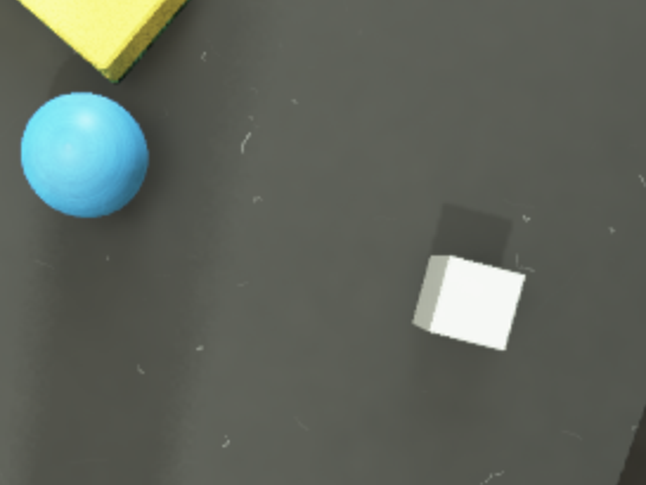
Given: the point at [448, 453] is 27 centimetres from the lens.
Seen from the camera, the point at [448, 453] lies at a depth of 27 centimetres.
